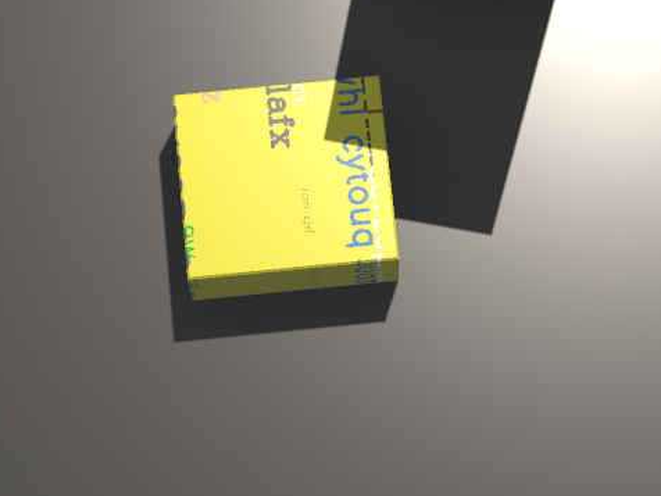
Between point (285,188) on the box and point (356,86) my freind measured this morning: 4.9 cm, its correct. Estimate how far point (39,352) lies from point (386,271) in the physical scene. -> I get 13.7 cm.
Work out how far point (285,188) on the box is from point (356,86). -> You said it's 4.9 cm.
